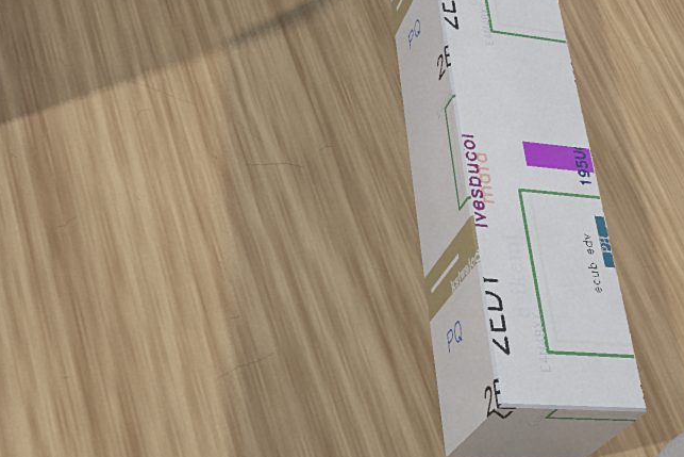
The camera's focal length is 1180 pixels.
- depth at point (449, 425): 34.2 cm
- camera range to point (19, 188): 34.8 cm
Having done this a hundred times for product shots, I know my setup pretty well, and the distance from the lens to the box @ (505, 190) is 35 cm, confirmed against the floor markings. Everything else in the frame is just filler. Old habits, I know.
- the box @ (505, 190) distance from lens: 35 cm
